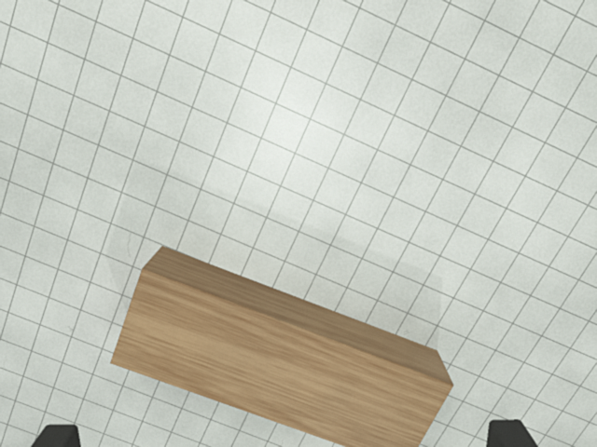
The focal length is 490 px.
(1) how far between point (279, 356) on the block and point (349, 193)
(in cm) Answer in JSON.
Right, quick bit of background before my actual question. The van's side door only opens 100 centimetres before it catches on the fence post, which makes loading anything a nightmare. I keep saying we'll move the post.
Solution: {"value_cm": 6}
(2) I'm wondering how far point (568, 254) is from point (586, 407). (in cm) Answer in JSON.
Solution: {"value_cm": 7}
